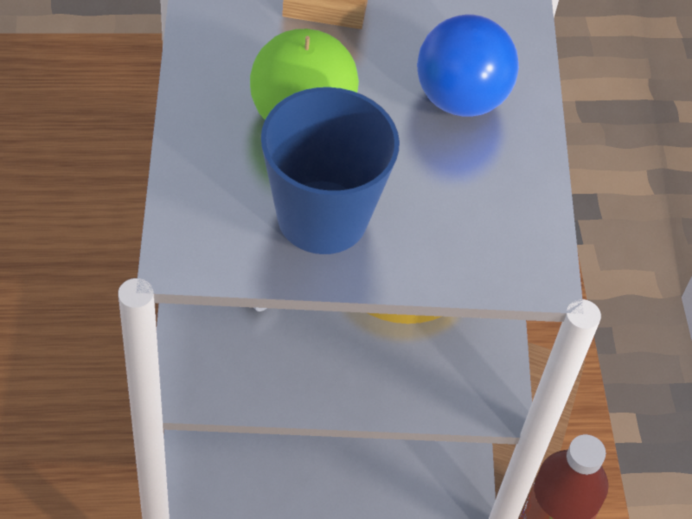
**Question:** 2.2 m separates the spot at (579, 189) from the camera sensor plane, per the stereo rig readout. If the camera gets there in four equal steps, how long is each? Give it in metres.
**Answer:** 0.55 m

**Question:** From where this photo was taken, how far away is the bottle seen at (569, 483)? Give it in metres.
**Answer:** 1.113 m

